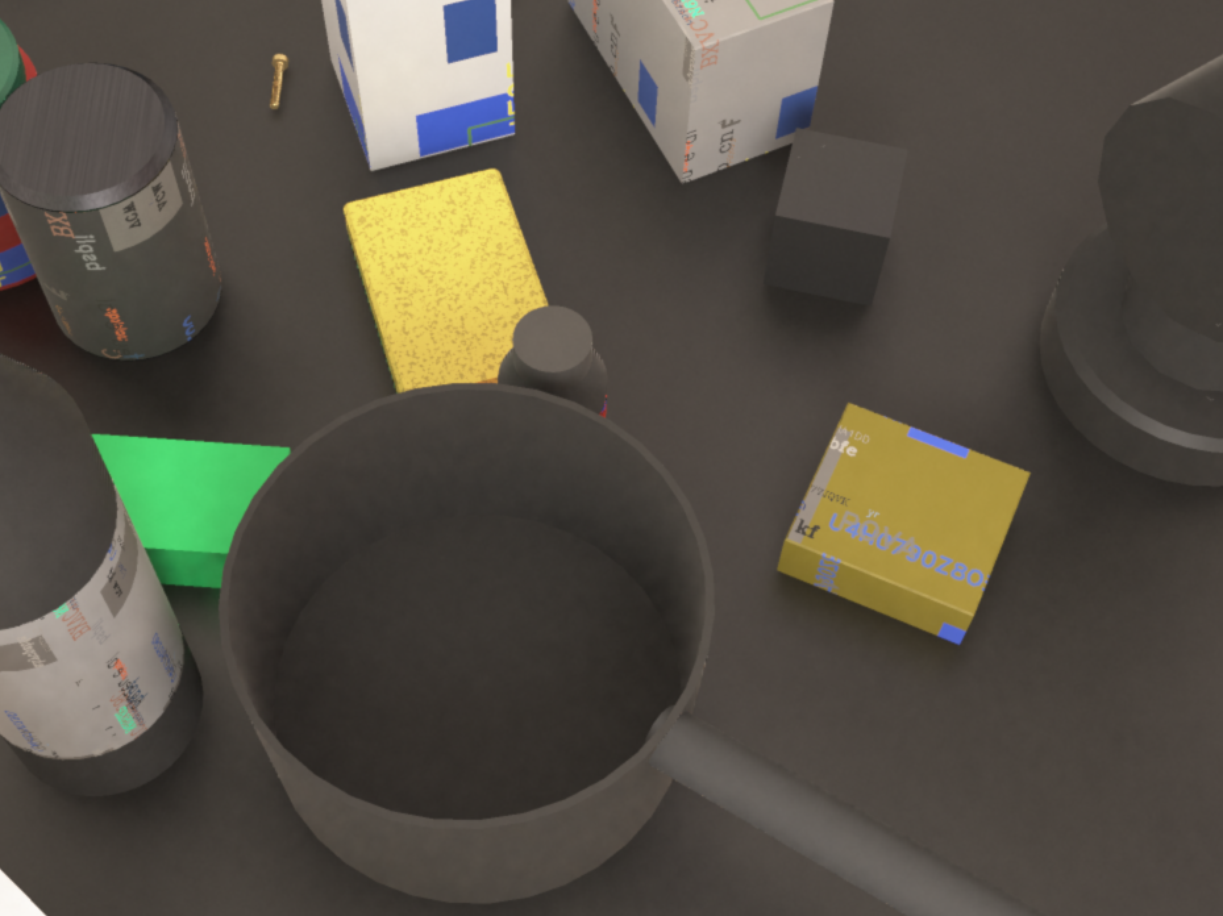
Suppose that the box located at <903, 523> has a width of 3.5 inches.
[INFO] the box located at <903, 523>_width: 3.5 inches
